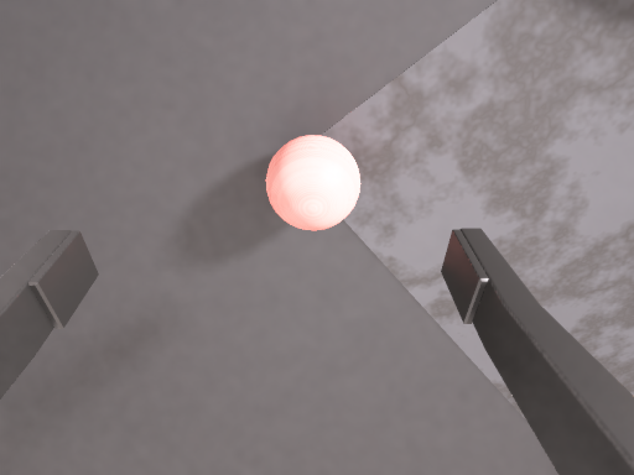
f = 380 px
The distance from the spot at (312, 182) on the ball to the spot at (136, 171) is 9.3 cm.
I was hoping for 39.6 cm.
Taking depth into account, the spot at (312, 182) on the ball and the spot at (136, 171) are 9.3 cm apart.
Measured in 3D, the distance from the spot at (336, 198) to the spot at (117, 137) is 10.5 cm.
